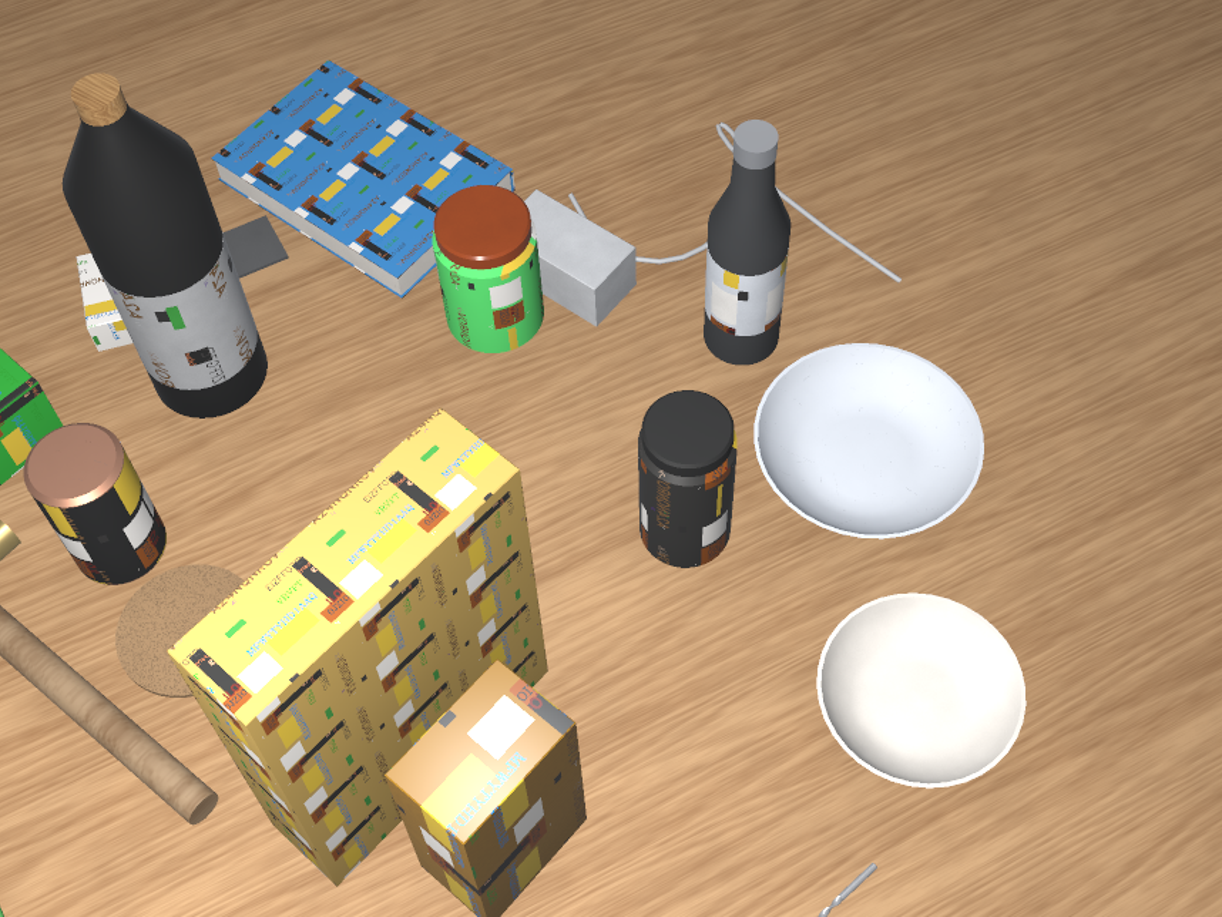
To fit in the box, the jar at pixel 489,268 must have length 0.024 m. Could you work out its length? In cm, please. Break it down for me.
Distance ≈ 123.3 cm
Opposite edges: (479, 185), (496, 352)
Size in pixels = √((496 - 479)² + (352 - 185)²) = 168 px
Focal length ≈ 1620 px
True size = distance × size in pixels / focal length = 123.3 × 168 / 1620 = 12.8 cm
